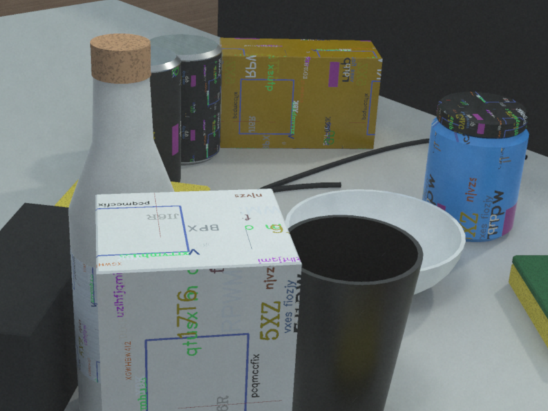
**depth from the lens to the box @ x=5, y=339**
507 mm

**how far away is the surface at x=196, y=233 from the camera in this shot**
395 mm

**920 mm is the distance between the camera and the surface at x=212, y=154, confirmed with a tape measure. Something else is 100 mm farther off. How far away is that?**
1020 mm

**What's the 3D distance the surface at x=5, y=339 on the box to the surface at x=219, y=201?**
163 mm

